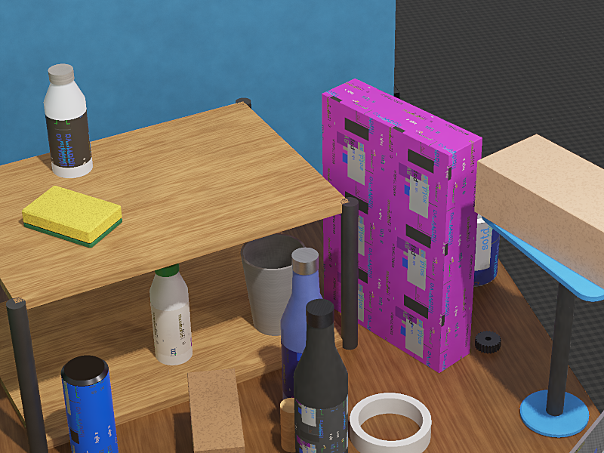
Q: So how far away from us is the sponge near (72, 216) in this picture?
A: 1.66 metres
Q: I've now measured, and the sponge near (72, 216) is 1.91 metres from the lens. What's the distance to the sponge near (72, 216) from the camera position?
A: 1.91 metres
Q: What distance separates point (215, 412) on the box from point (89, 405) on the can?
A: 0.16 metres
